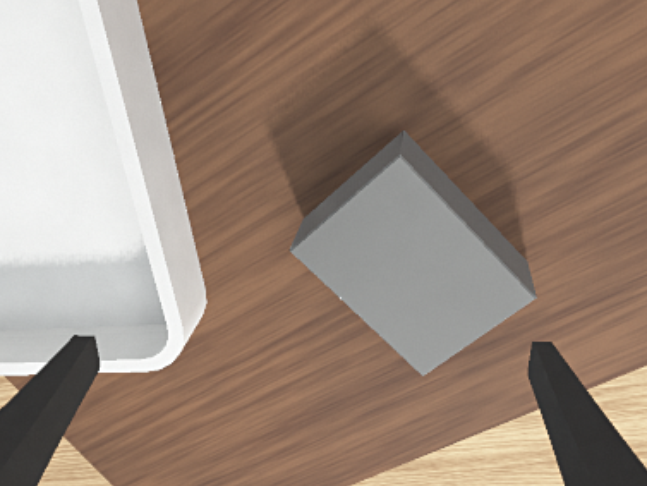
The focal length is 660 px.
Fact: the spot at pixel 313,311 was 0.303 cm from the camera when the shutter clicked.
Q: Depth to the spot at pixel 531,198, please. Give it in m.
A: approx. 0.263 metres
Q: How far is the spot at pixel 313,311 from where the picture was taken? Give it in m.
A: It looks closer to 0.303 metres, so I'd double-check that 0.303 cm.
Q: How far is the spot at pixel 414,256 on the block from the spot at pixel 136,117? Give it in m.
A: approx. 0.115 metres
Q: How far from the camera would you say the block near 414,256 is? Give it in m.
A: approx. 0.248 metres
